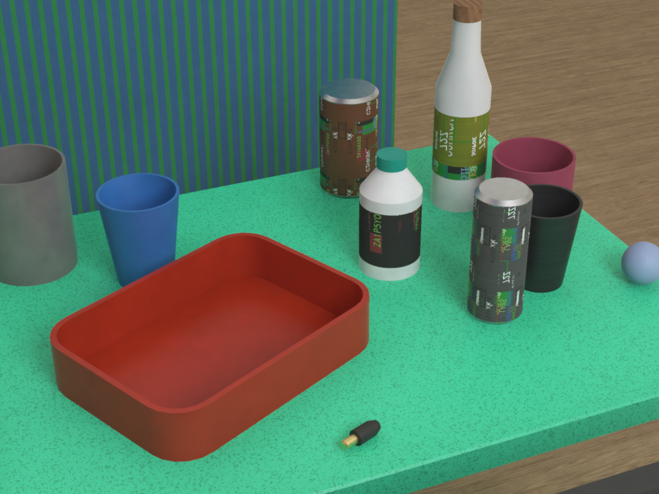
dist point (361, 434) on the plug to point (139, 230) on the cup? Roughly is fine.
31 centimetres.
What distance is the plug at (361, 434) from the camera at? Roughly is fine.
98 centimetres.
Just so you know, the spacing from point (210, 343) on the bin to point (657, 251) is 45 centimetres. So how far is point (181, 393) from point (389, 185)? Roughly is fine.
29 centimetres.
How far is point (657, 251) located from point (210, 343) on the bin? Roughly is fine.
45 centimetres.
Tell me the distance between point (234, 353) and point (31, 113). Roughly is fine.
63 centimetres.
